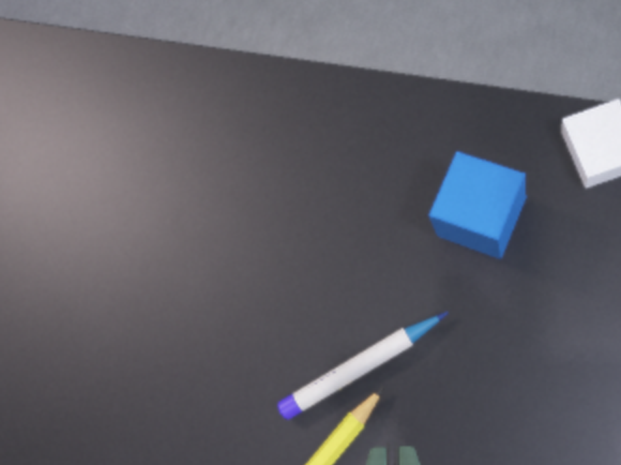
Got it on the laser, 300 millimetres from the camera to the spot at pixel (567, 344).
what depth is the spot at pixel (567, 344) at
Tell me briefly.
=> That's 300 millimetres.
